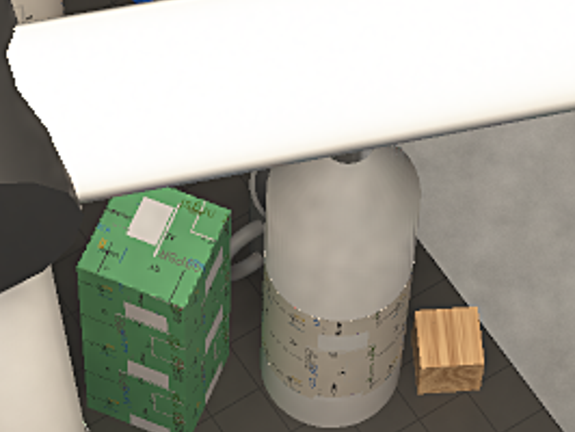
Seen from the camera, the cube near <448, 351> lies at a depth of 6.8ft.
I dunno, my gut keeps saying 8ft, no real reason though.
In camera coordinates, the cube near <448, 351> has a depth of 6.8ft.
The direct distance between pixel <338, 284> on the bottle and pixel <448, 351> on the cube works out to 0.6ft.
